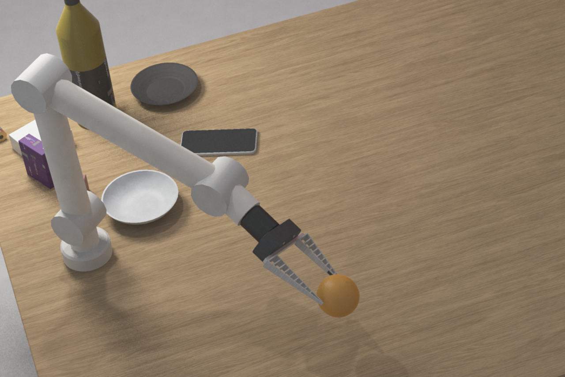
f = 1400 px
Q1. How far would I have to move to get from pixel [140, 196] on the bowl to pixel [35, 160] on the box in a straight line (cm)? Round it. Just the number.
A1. 22

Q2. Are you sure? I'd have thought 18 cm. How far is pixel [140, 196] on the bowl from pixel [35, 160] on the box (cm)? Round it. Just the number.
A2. 22

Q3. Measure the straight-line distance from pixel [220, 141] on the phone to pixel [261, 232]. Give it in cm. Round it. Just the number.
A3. 52

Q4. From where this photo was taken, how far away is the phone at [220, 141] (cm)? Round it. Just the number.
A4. 285

